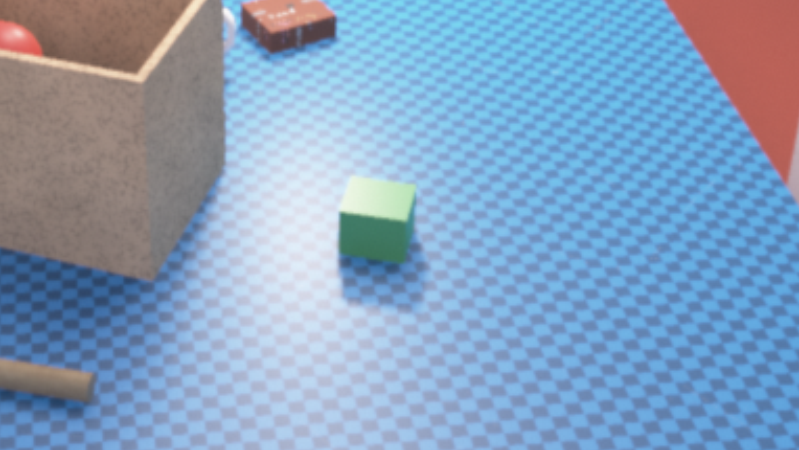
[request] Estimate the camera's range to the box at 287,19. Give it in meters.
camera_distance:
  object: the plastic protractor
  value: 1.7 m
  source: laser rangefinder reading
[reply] Close to 1.91 m.
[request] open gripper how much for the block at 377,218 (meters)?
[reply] Close to 0.07 m.
